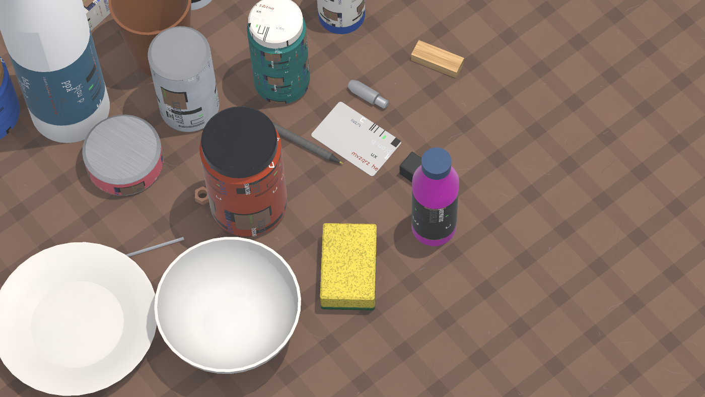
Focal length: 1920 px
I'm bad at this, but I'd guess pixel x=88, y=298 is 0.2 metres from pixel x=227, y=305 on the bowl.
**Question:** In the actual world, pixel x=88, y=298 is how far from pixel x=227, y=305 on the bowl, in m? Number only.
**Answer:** 0.15

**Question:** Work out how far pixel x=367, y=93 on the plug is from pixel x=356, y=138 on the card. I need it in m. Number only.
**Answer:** 0.05

